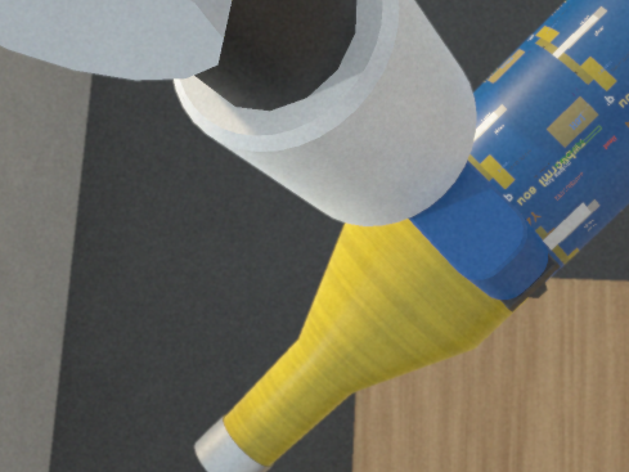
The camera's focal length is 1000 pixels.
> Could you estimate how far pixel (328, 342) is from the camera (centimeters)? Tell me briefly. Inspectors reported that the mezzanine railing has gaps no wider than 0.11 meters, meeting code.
The depth is 39.9 centimetres.
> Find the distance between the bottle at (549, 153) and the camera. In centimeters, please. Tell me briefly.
It's about 36.6 centimetres away.
